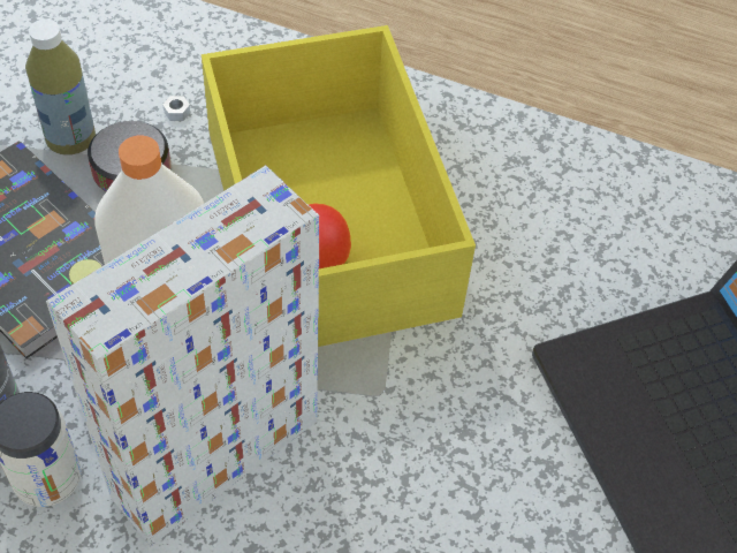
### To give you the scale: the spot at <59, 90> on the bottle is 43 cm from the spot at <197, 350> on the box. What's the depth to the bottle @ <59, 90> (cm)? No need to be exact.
The camera is 110 cm from the bottle @ <59, 90>.

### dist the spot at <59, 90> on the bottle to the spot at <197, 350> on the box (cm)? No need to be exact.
I'll go with the given 43 cm.

